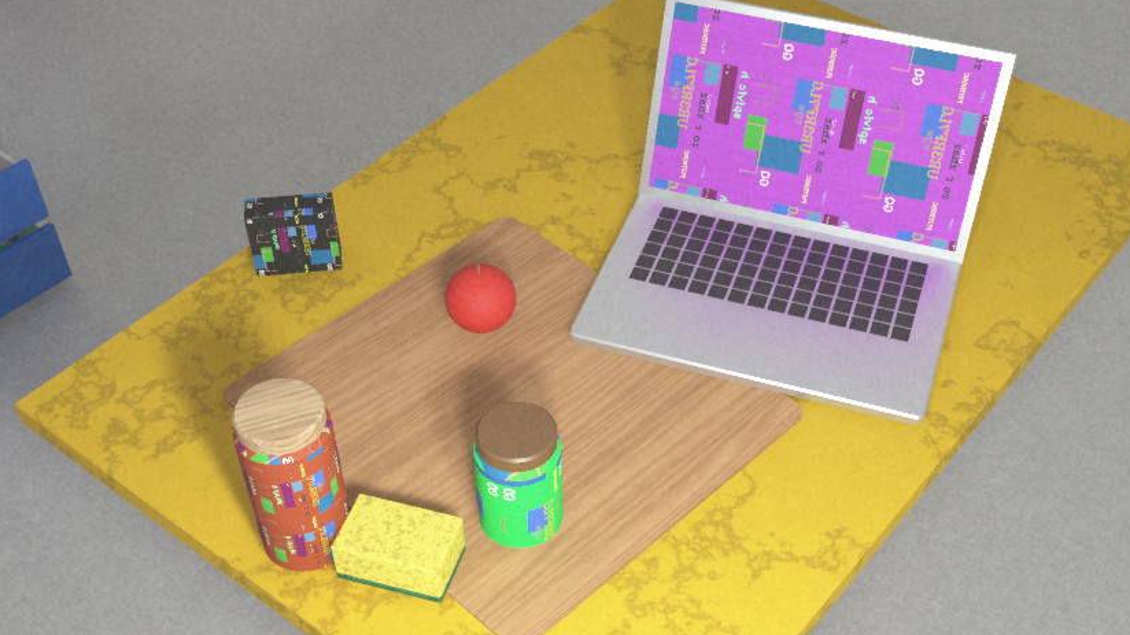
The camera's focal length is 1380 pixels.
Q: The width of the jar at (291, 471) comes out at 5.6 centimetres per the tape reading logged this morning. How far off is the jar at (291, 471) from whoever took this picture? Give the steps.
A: Real size ~ 5.6 cm (given)
Edge pixels: (247, 486), (339, 463)
Apparent size = sqrt((339 - 247)**2 + (486 - 463)**2) = 95 px
Distance = focal length * real size / apparent size = 1380 * 5.6 / 95 = 81.3 cm
